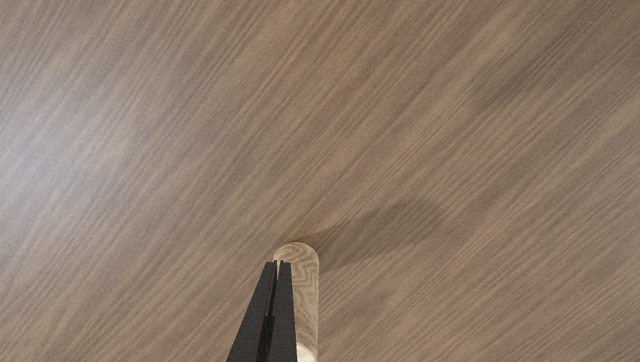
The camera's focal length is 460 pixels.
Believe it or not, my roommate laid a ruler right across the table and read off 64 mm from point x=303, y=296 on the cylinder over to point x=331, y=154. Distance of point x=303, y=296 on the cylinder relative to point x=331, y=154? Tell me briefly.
You said it's 64 mm.
